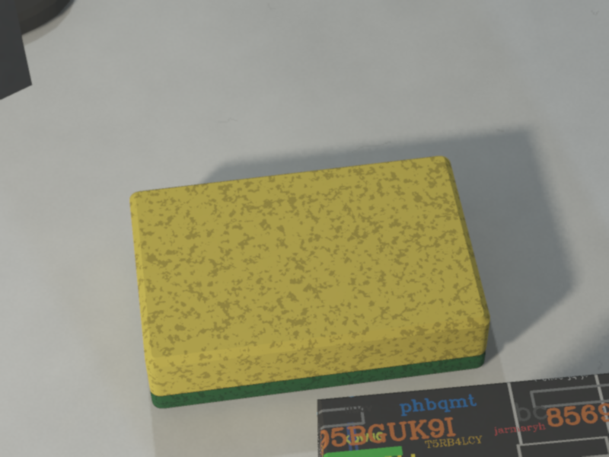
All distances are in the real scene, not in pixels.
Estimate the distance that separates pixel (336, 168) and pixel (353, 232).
~24 millimetres
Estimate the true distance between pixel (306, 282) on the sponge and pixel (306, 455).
~48 millimetres
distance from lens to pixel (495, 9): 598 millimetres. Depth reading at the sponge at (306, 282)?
~491 millimetres
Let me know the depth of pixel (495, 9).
598 millimetres
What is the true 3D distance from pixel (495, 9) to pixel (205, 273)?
~173 millimetres
